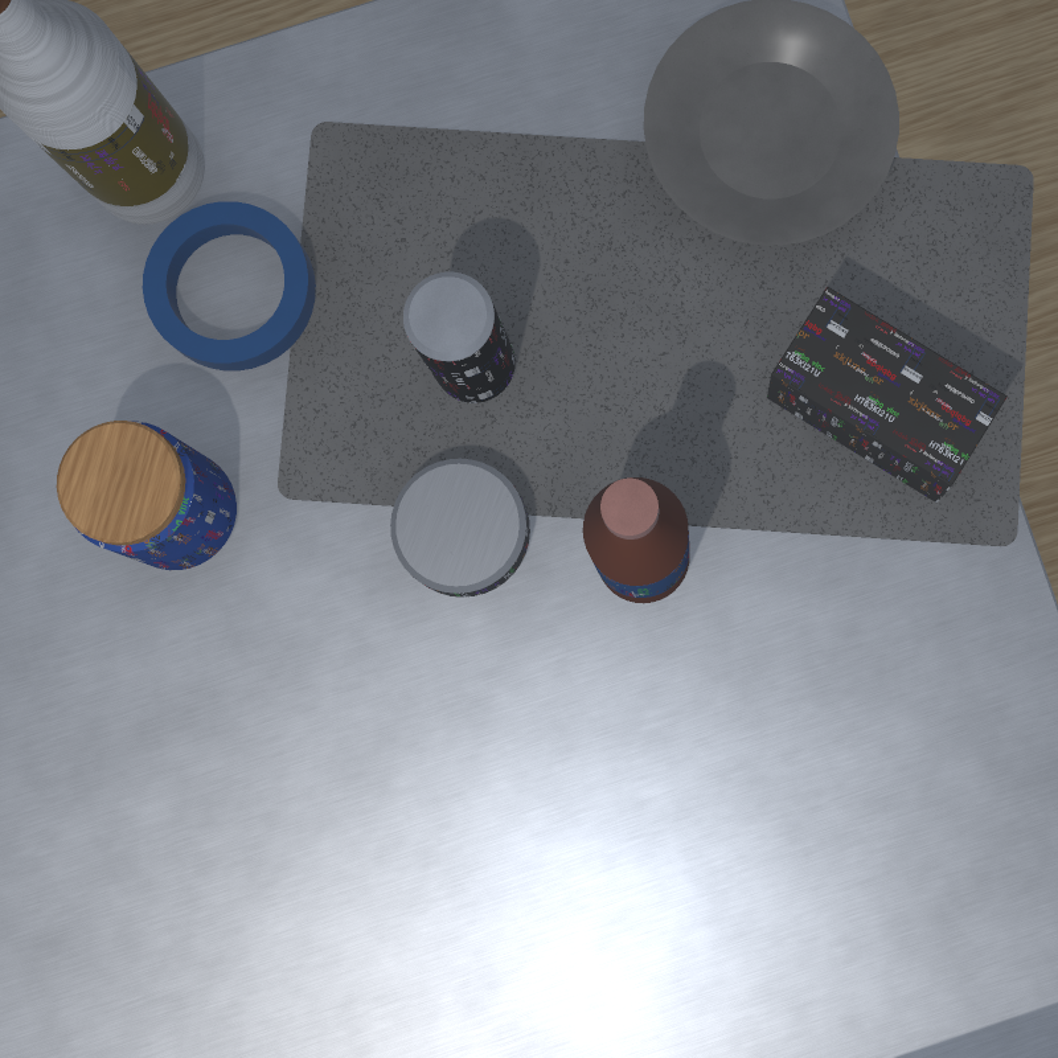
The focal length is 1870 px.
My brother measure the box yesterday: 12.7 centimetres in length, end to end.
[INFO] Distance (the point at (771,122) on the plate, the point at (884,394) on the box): 21.8 centimetres
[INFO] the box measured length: 12.7 centimetres
